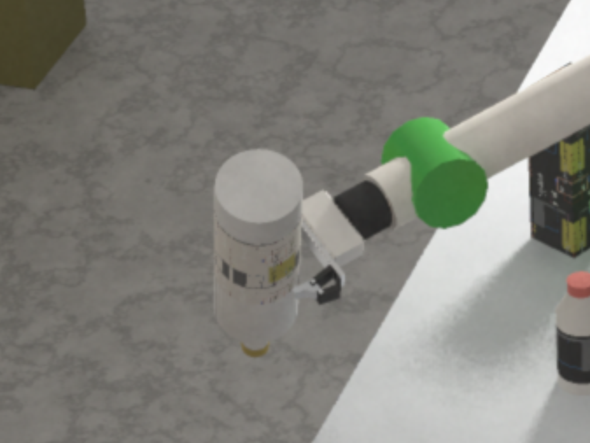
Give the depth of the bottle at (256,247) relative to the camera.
11.6 feet

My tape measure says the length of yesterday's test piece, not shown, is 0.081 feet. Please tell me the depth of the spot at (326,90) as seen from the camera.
18.4 feet

